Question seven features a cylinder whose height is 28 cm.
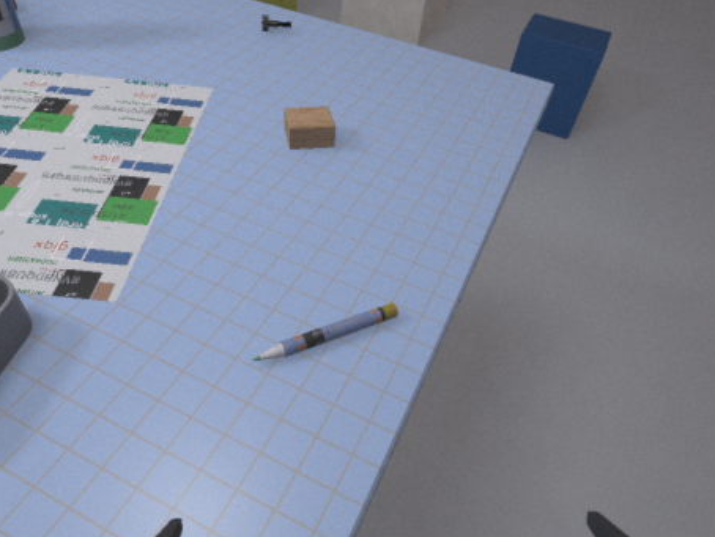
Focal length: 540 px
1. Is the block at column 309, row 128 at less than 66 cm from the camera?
yep
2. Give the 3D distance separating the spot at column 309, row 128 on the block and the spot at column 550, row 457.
87.6 cm
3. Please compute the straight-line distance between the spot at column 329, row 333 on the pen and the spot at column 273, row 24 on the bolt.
47.7 cm
